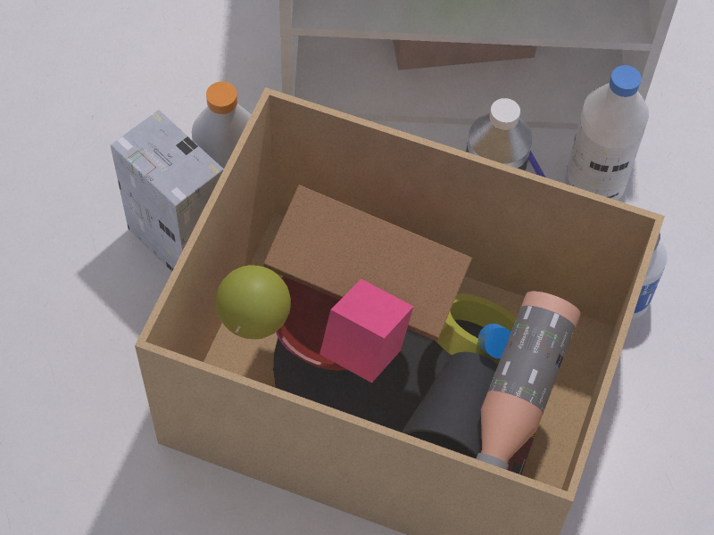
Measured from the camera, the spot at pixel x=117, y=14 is 176 cm away.
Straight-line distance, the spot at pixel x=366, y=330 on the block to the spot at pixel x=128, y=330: 35 cm.
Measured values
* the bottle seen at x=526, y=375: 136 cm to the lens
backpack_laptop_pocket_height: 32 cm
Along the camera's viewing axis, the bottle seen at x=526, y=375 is 136 cm out.
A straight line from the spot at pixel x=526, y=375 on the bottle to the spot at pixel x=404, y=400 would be 19 cm long.
